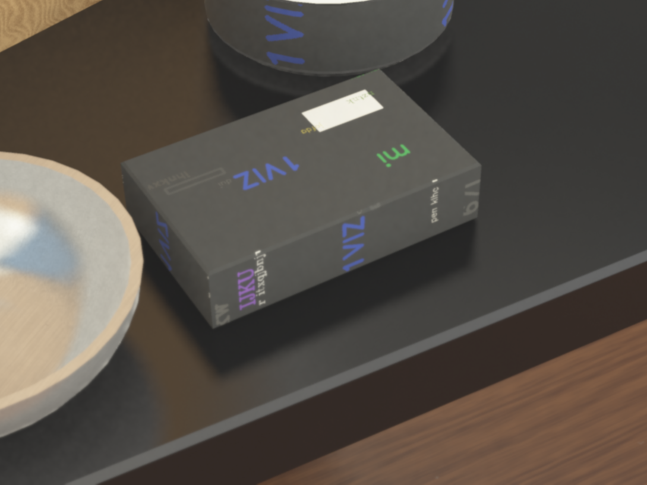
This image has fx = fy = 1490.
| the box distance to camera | 40.9 centimetres |
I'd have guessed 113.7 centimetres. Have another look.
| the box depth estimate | 40.9 centimetres |
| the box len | 9 centimetres |
